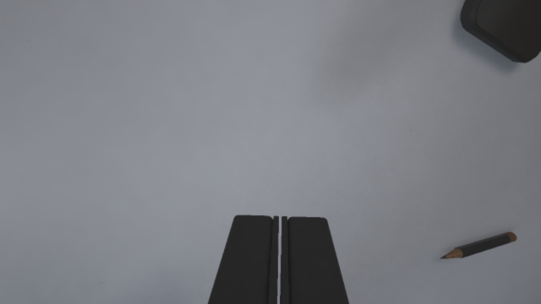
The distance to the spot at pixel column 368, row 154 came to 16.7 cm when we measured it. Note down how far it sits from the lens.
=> 16.7 cm
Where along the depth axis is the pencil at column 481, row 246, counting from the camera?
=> 25.6 cm
